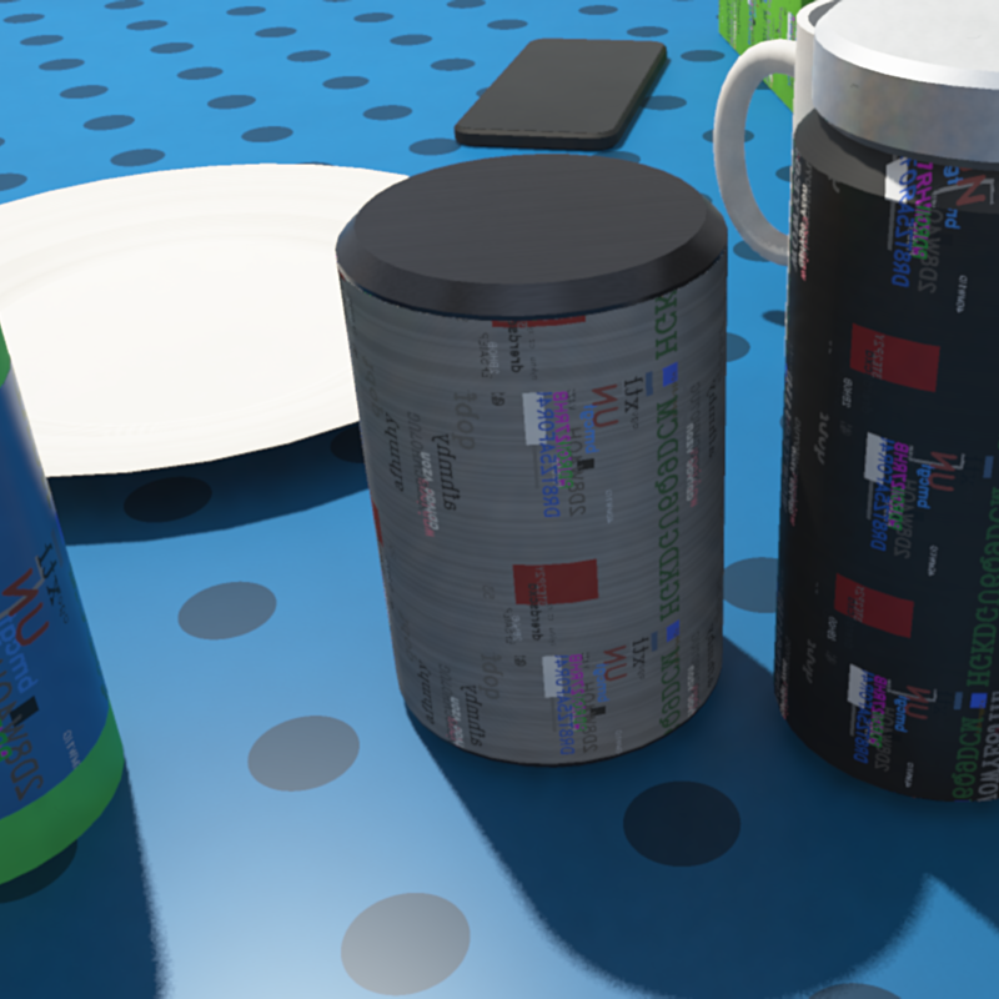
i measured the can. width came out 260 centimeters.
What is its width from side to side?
I think there's been a mix-up: it looks like 7 centimeters, not 260 centimeters.
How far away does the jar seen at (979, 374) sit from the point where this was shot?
About 23 centimeters.
